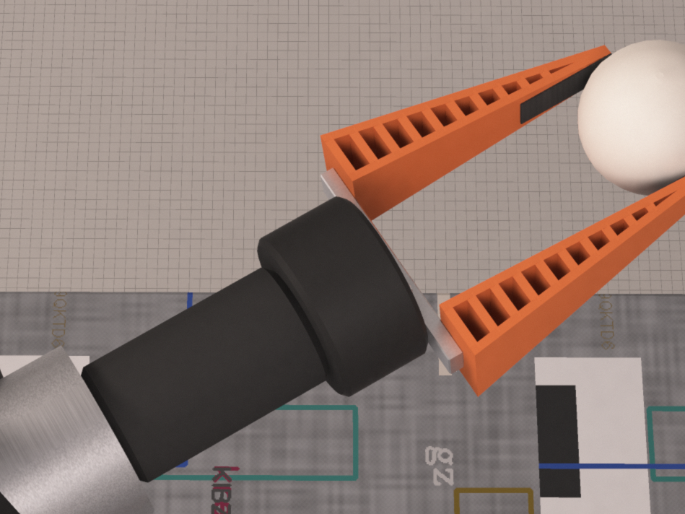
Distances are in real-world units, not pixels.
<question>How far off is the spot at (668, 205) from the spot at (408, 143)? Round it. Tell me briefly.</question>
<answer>Roughly 0.1 m.</answer>
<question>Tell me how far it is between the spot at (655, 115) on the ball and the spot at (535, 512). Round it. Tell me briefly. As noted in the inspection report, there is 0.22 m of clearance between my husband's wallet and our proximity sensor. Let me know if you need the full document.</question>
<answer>approx 0.3 m</answer>
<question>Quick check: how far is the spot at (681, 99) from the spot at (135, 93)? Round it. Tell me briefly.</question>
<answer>Estimated: 1.06 m.</answer>
